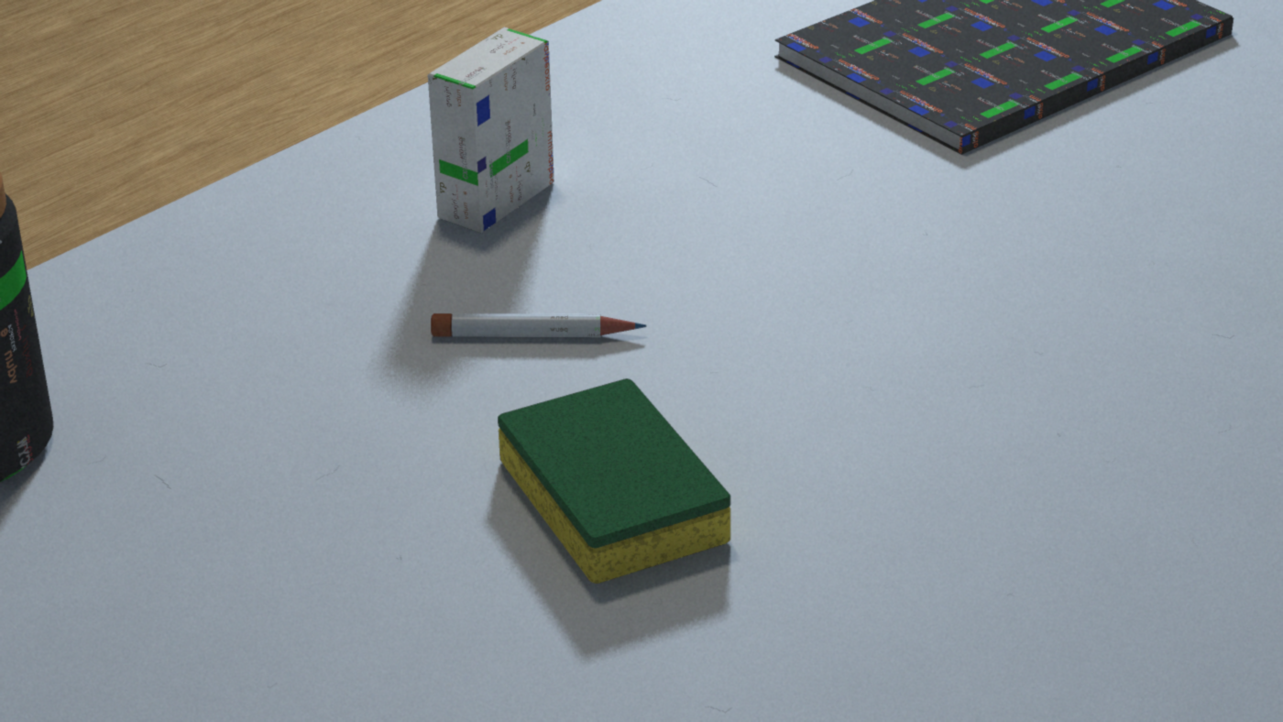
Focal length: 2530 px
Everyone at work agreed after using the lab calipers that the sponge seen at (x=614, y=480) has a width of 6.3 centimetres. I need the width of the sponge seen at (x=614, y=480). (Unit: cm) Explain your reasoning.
Actual size: about 6.3 cm, as given
So the width is 6.3 cm.
